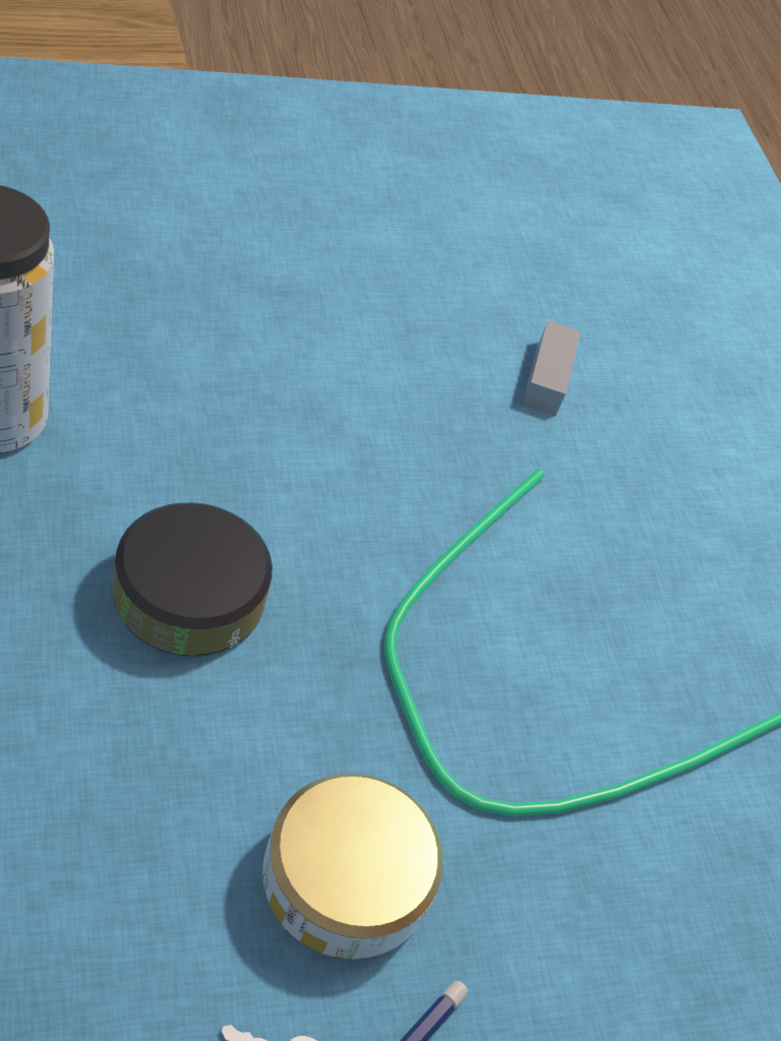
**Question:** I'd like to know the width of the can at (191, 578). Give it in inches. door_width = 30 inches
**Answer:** 3.3 inches

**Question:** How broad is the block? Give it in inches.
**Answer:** 1 inch

